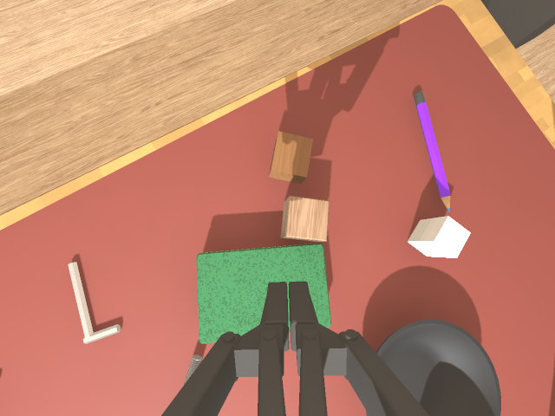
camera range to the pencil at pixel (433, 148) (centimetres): 24.7
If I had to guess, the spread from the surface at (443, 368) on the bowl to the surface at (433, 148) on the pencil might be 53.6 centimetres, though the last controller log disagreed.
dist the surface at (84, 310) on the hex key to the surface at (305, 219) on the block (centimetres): 18.3
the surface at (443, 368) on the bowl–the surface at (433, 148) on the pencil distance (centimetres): 20.1
